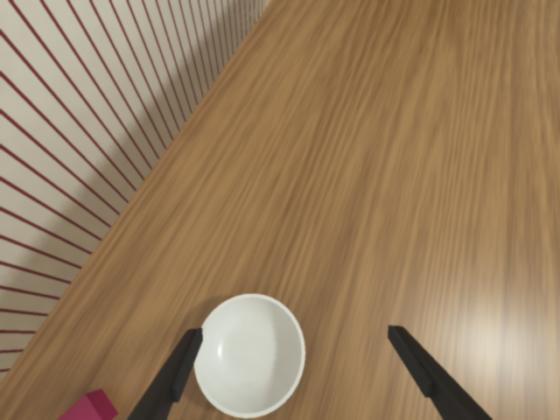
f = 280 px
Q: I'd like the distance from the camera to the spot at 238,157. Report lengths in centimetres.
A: 35.4 centimeters
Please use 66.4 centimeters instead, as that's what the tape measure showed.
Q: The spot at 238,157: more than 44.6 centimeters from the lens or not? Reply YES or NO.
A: YES
